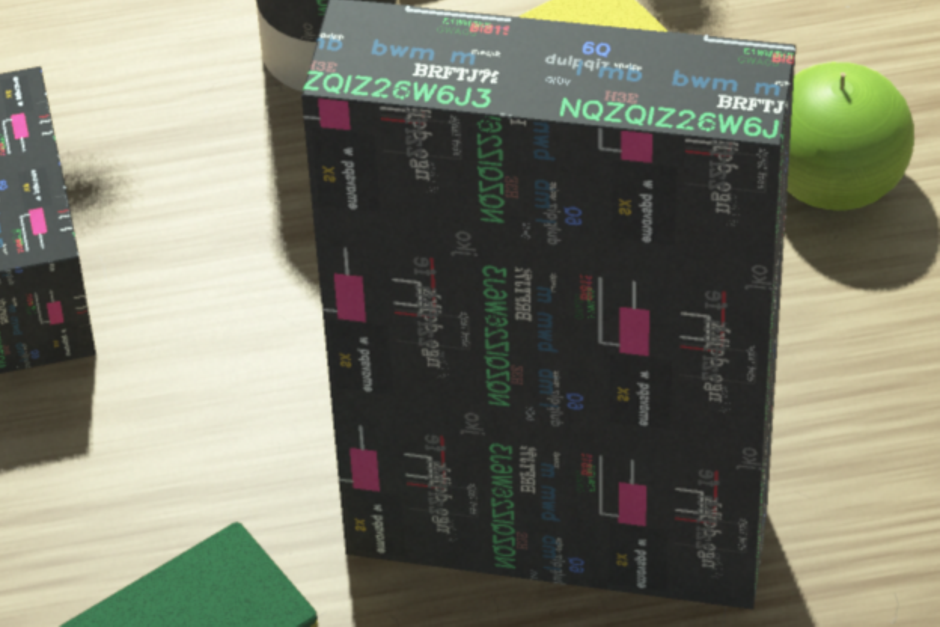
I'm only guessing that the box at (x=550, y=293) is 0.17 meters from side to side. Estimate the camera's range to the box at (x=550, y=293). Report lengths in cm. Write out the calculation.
True span ≈ 19.3 cm
Opposite edges: (320, 282), (777, 326)
Span in pixels = sqrt((777 - 320)^2 + (326 - 282)^2) = 459 px
Focal length ≈ 3340 px
Distance from the camera = focal length * true span / span in pixels = 3340 * 19.3 / 459 = 140.4 cm
